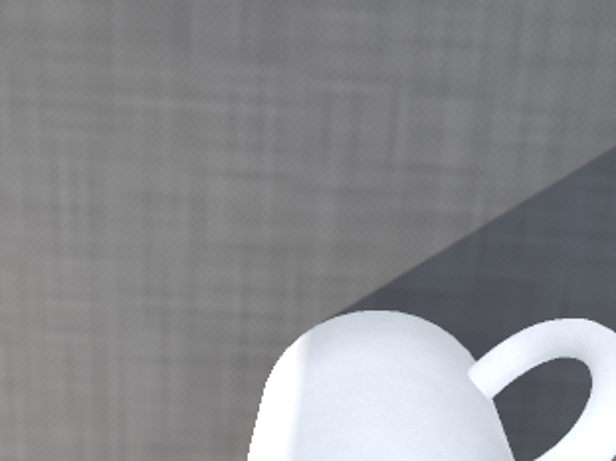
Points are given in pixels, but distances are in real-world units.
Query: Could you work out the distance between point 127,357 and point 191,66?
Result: roughly 8.7 centimeters
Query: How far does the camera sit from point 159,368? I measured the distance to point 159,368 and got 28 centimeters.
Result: 28 centimeters
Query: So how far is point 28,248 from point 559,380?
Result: roughly 16.1 centimeters
